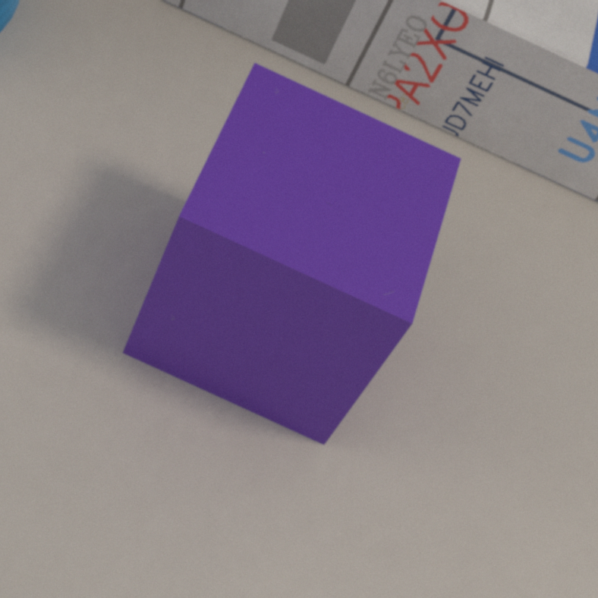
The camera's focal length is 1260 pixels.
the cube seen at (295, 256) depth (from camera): 23.7 cm
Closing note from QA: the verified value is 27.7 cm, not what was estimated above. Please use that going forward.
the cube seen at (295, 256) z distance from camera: 27.7 cm
